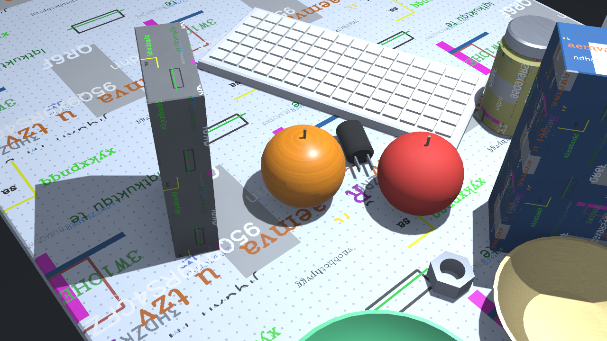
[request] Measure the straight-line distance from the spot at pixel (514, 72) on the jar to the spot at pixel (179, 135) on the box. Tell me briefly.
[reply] Approximately 336 mm.
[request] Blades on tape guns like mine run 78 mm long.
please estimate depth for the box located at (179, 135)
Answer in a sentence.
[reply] I'd say 427 mm.
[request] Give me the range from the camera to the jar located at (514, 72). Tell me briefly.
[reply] Approximately 588 mm.
